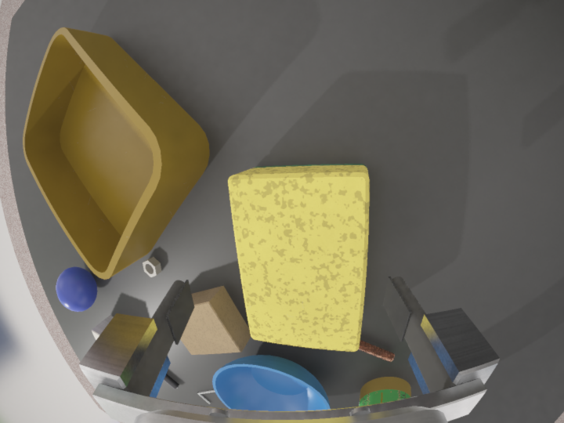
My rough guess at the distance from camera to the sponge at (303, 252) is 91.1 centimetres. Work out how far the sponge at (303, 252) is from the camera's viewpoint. Approximately 14.2 centimetres
